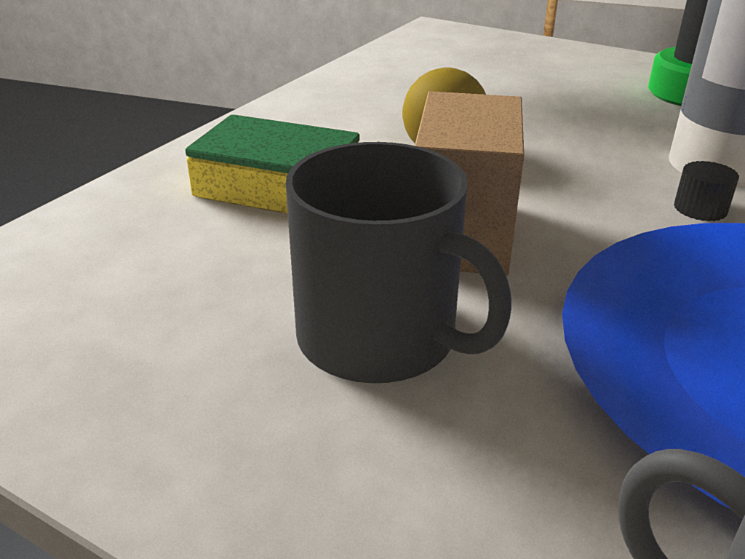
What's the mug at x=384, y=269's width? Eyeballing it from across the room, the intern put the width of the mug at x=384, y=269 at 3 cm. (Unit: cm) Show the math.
Depth ≈ 33.5 cm
Opposite edges: (292, 268), (493, 254)
Apparent span = sqrt((493 - 292)^2 + (268 - 254)^2) = 201 px
Focal length ≈ 740 px
Physical span = depth * apparent span / focal length = 33.5 * 201 / 740 = 9.1 cm
